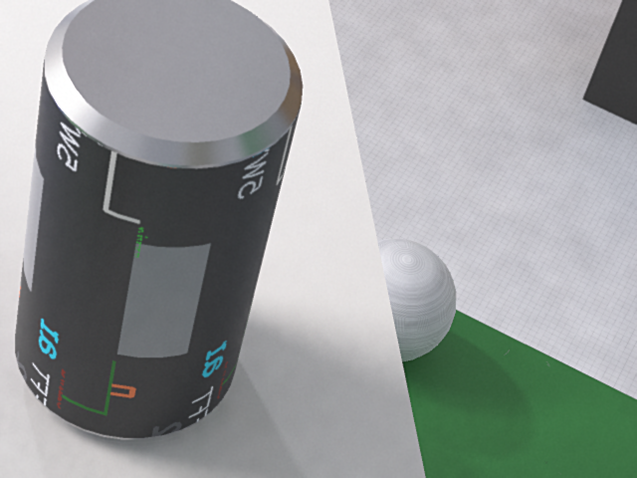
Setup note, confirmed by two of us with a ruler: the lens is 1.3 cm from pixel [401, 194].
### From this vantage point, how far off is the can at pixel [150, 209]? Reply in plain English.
About 46.2 cm.

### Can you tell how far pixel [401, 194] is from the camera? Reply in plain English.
About 226.5 cm, going by the photo. Is 1.3 cm a typo?

